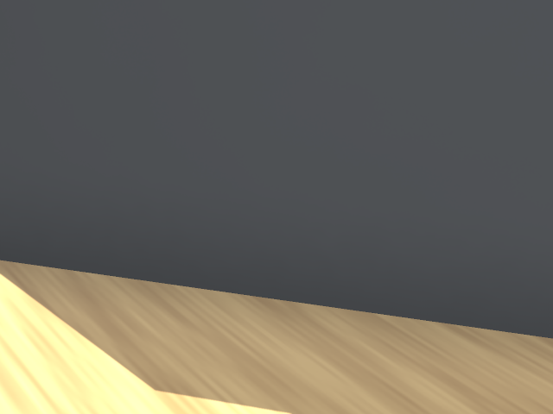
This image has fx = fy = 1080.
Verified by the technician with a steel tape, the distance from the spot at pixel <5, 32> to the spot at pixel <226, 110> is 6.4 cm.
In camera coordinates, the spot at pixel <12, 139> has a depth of 29.5 cm.
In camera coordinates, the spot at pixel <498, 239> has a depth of 26.3 cm.
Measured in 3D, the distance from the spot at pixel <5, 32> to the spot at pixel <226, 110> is 6.4 cm.
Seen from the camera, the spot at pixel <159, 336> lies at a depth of 26.1 cm.
